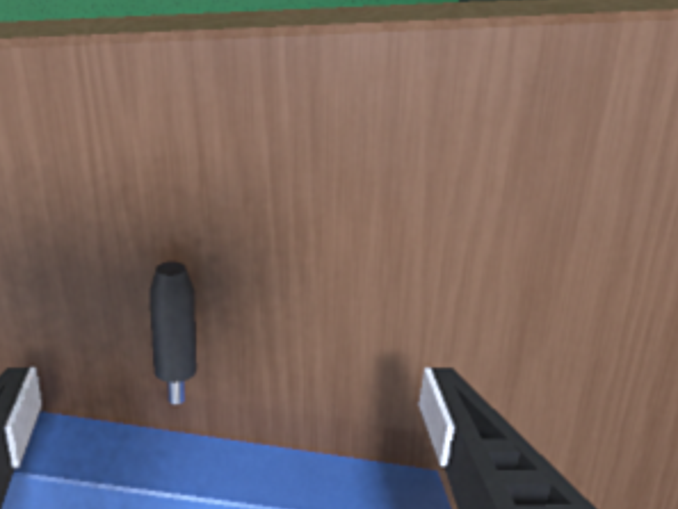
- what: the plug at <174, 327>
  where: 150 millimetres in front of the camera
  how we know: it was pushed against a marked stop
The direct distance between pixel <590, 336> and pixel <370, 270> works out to 57 millimetres.
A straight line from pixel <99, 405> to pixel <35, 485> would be 25 millimetres long.
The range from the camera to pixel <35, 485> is 149 millimetres.
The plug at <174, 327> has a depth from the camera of 150 millimetres.
